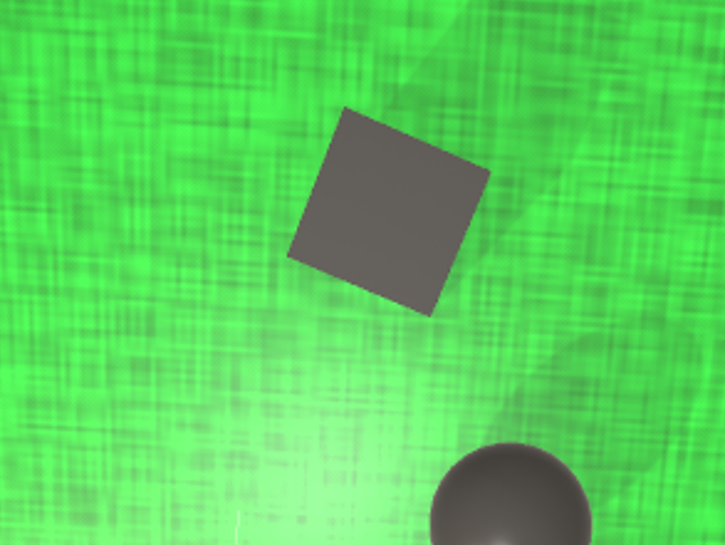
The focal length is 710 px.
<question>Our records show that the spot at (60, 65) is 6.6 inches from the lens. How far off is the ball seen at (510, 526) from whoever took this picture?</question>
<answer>The camera is 4.8 inches from the ball seen at (510, 526).</answer>
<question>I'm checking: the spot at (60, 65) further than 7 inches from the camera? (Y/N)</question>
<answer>N.</answer>
